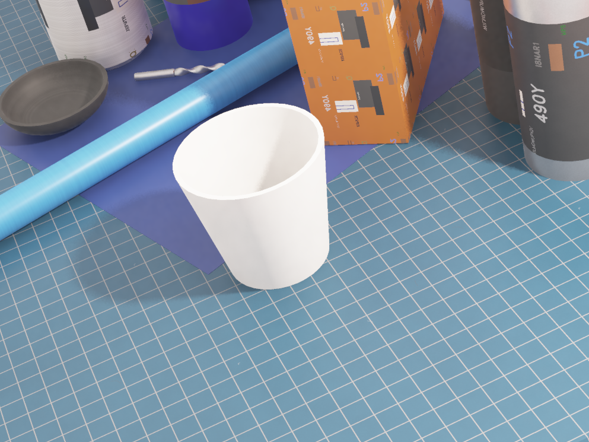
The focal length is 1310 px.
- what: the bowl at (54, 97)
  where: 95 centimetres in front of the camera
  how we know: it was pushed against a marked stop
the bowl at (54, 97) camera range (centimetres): 95
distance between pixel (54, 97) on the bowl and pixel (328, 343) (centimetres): 34.9
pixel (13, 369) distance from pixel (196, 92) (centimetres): 23.4
